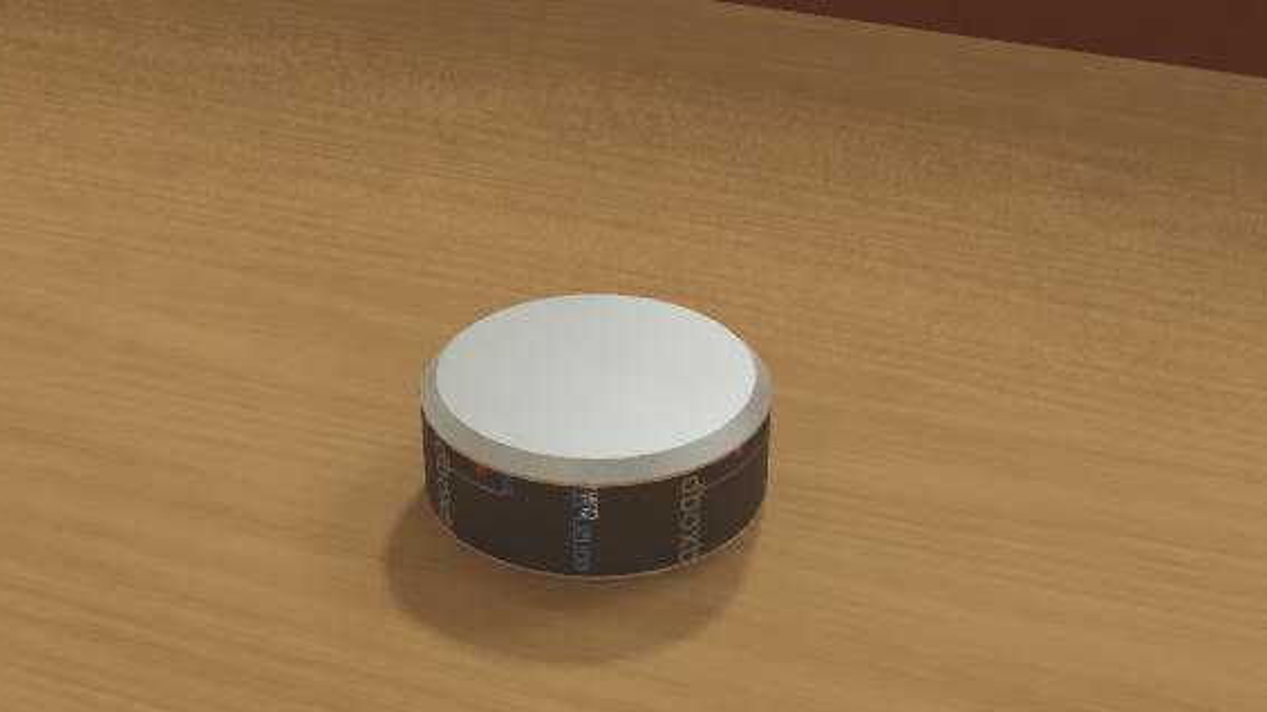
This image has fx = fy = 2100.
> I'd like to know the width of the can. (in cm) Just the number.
8.1
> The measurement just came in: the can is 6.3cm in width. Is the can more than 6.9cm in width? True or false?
false
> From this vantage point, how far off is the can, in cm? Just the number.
37.3
